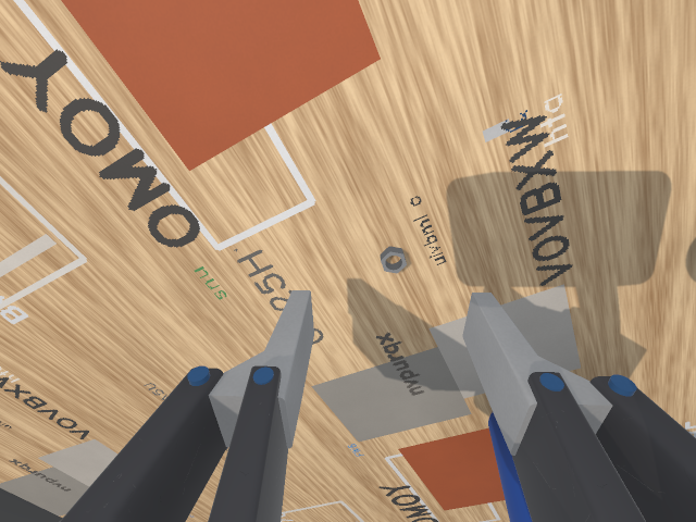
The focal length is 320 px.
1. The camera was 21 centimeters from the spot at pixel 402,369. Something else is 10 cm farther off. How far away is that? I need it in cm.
31
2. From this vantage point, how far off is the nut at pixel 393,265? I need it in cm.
16.6
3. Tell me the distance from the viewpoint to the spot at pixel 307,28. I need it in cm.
11.7
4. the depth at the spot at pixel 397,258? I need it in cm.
16.7
